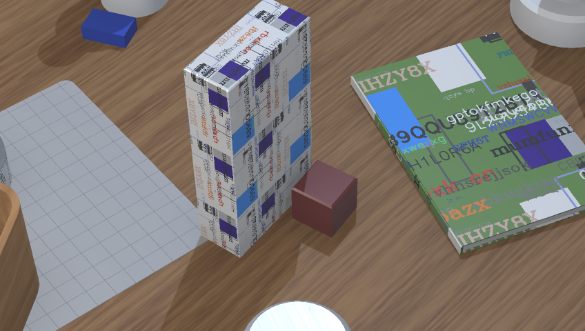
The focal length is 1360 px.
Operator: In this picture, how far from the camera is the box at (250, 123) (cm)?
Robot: 90.5 cm.
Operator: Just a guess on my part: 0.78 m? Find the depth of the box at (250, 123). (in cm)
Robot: 90.5 cm.
